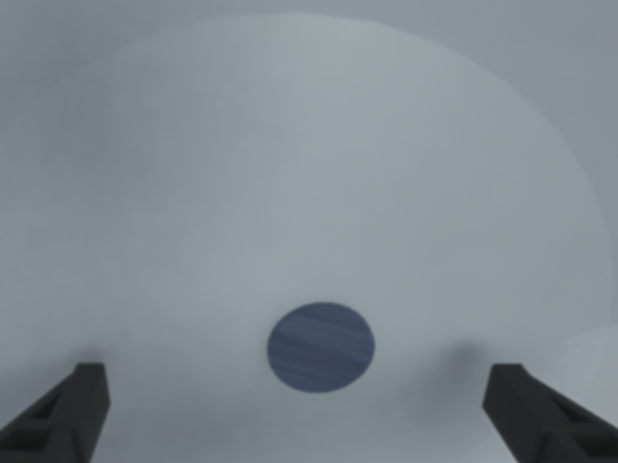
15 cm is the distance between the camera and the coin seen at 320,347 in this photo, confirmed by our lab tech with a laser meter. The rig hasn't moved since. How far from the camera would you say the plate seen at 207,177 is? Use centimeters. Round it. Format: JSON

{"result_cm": 13}

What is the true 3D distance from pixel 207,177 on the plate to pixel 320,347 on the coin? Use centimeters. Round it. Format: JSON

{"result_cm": 6}

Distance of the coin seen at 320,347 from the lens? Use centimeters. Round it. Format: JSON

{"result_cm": 15}

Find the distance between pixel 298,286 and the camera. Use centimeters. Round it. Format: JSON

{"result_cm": 14}

